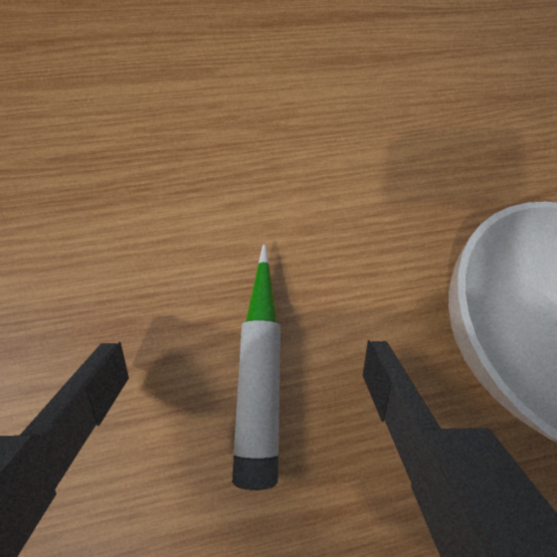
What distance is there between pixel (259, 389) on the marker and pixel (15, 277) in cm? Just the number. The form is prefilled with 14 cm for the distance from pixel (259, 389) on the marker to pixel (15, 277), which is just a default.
13.5
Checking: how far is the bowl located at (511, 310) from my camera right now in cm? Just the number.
15.3
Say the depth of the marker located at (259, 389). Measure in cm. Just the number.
12
